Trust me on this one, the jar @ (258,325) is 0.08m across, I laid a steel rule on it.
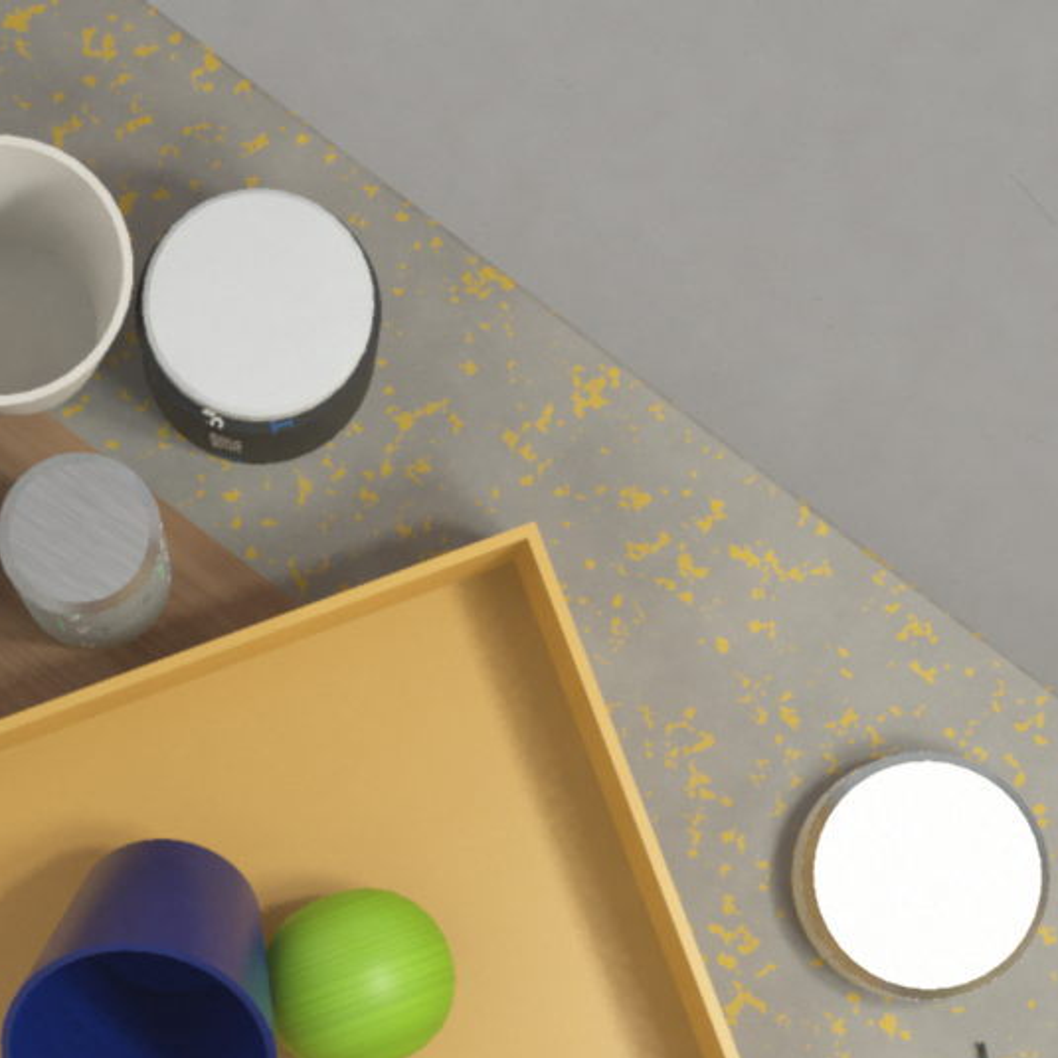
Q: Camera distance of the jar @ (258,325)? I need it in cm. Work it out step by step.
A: Real size ≈ 8.0 cm (your figure)
Opposite edges: (137, 326), (380, 326)
Size in pixels = 380 - 137 = 243 px
Focal length ≈ 4110 px
Depth = focal length × real size / size in pixels = 4110 × 8.0 / 243 = 135.3 cm
